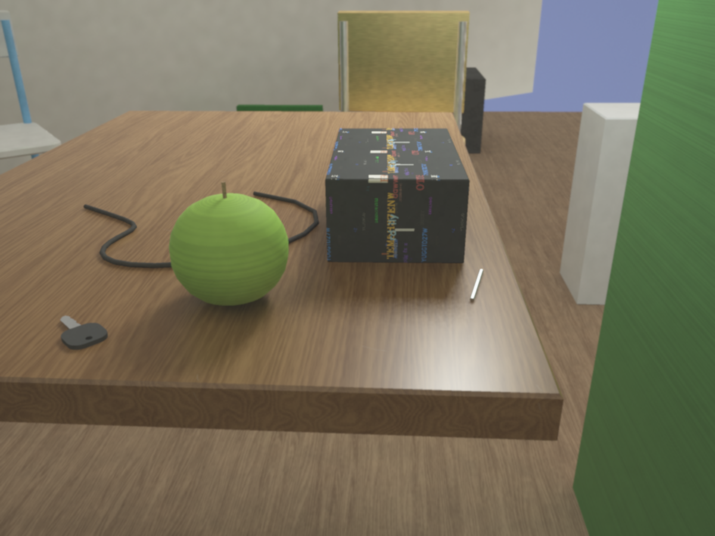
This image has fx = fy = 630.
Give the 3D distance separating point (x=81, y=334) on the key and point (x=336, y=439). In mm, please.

1123 mm

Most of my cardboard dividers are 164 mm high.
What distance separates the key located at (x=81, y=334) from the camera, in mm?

370 mm

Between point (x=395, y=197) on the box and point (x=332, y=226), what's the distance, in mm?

50 mm

